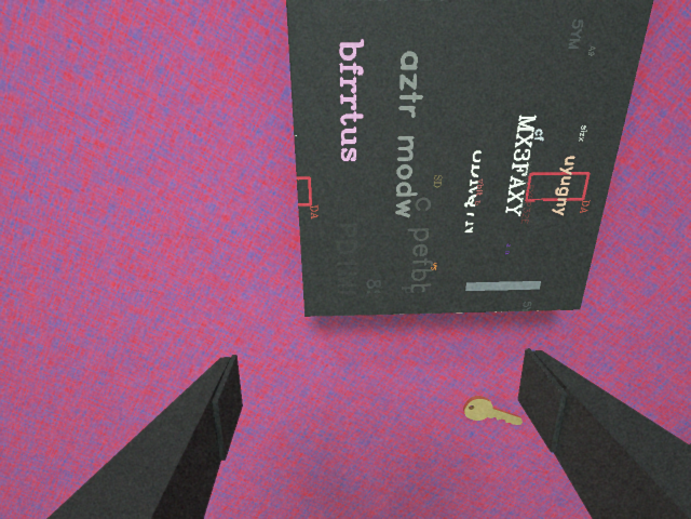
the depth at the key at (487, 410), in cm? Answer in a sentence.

The distance from the camera to the key at (487, 410) is 29.1 centimetres.

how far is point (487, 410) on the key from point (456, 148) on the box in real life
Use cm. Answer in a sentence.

As the crow flies, point (456, 148) on the box to point (487, 410) on the key is 19 centimetres.

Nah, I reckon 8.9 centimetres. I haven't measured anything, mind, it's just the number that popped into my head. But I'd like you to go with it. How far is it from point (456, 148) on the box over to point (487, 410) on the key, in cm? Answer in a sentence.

As the crow flies, point (456, 148) on the box to point (487, 410) on the key is 19 centimetres.

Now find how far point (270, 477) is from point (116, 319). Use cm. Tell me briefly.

Straight-line distance, point (116, 319) to point (270, 477): 16.4 centimetres.

